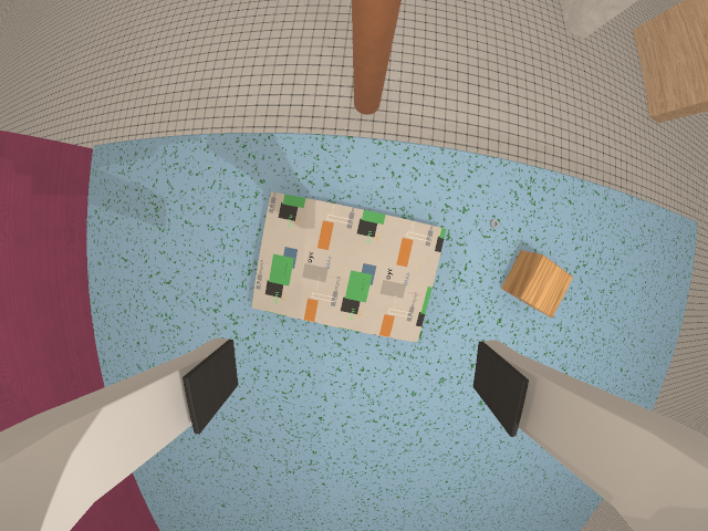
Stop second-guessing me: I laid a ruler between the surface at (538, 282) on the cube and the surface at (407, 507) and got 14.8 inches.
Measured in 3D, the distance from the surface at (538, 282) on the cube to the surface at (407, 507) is 14.8 inches.
